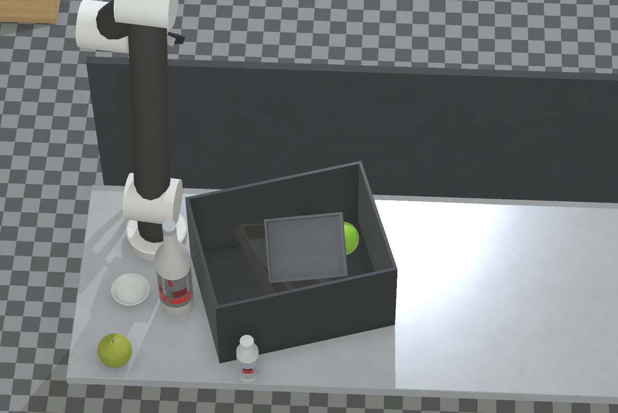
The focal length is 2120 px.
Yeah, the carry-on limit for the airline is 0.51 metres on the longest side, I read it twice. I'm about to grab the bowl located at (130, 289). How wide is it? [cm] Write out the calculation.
Depth ≈ 476.2 cm
Edge pixels: (111, 289), (149, 289)
Span in the image = 149 - 111 = 38 px
True span = depth × span in the image / focal length = 476.2 × 38 / 2120 = 8.5 cm
